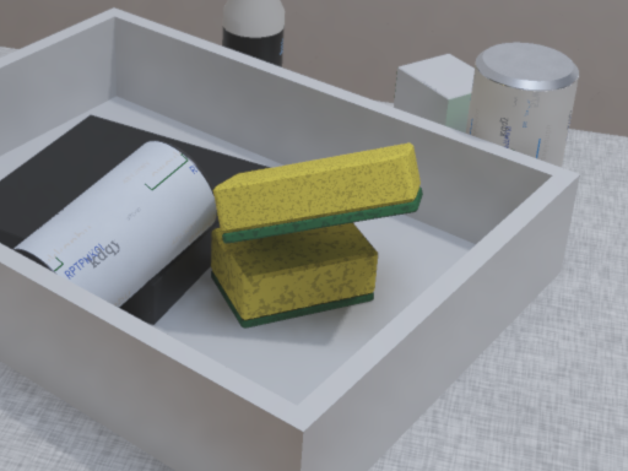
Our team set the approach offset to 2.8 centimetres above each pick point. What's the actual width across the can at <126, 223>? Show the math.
Distance ≈ 71.2 cm
Edge pixels: (90, 187), (157, 272)
Apparent size = √((157 − 90)² + (272 − 187)²) = 108 px
Focal length ≈ 1200 px
Actual size = distance × apparent size ÷ focal length = 71.2 × 108 ÷ 1200 = 6.4 cm
